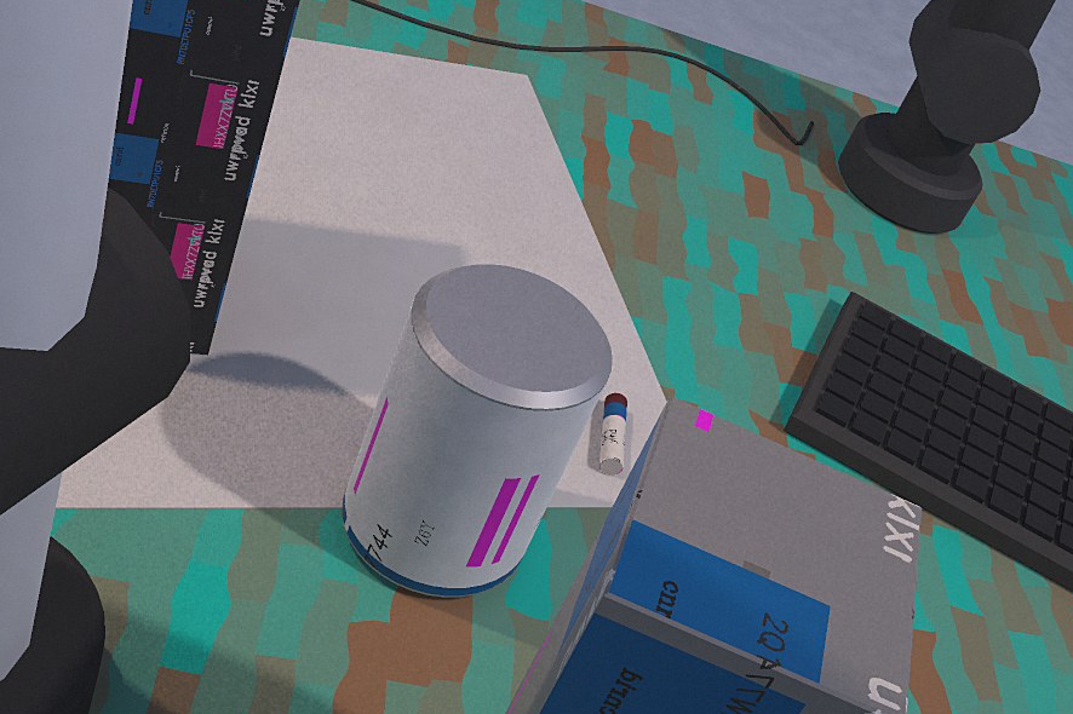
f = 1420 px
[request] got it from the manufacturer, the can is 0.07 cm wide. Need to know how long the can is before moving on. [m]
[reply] 0.126 m
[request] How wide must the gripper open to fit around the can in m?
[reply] I think there's been a mix-up: it looks like 0.07 m, not 0.07 cm.
